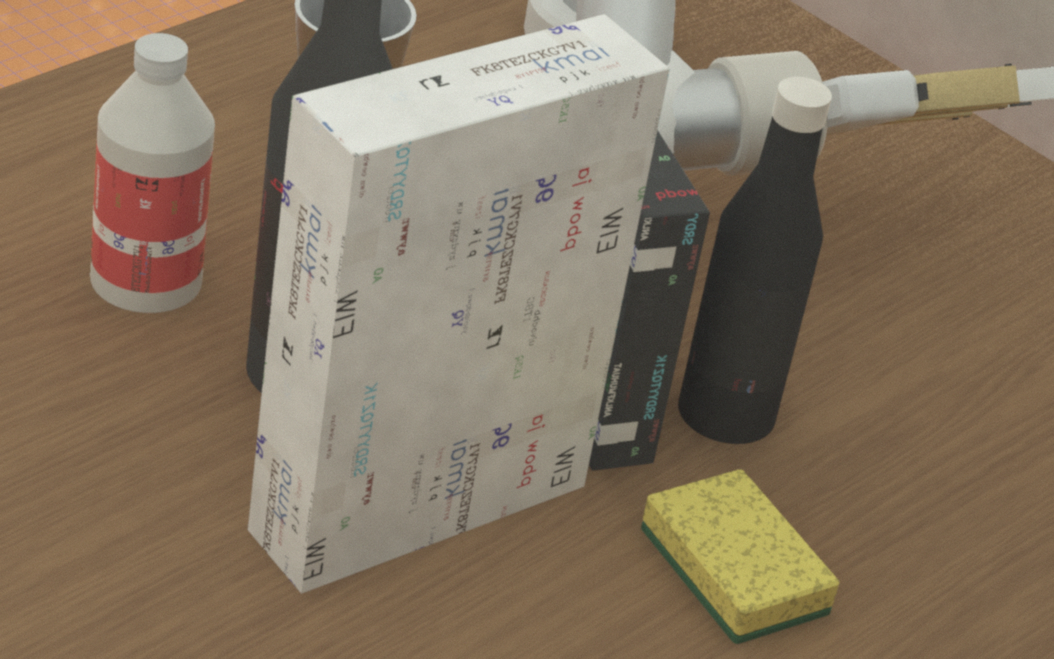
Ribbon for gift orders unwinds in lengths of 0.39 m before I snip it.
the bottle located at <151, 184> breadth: 0.07 m.
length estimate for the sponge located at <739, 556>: 0.1 m.
